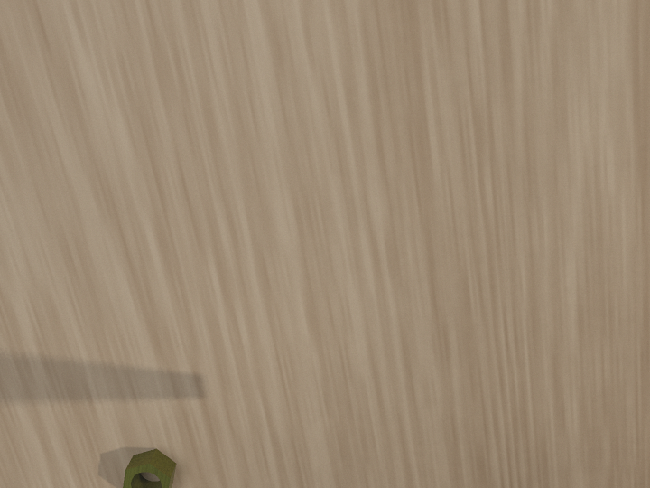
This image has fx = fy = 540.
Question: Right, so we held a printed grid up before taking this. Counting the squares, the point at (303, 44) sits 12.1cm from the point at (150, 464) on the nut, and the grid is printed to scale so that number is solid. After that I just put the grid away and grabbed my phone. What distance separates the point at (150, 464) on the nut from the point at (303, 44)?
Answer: I get 12.1cm.

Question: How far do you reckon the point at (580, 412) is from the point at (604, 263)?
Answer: 4.5cm

